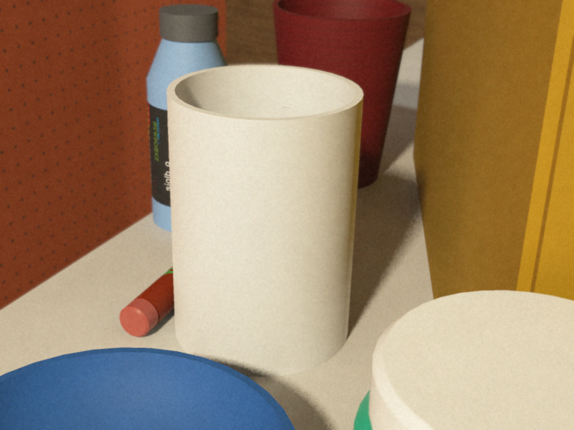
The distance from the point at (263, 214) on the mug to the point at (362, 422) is 14 cm.
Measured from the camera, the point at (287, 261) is 32 cm away.
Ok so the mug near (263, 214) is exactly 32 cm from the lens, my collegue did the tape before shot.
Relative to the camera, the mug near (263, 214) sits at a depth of 32 cm.
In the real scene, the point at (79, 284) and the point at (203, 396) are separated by 14 cm, point to point.
